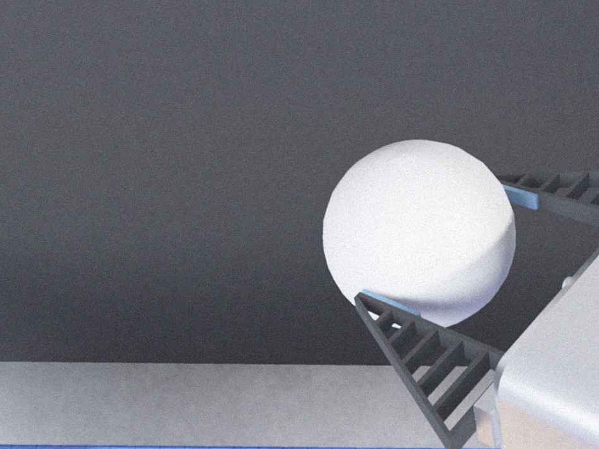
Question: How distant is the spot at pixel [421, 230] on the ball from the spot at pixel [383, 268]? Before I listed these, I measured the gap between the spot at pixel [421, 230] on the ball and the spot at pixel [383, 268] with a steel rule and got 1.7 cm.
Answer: 1.7 cm.

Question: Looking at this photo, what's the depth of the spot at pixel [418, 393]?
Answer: 22.7 cm.

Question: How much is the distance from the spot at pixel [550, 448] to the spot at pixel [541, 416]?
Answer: 1 cm.

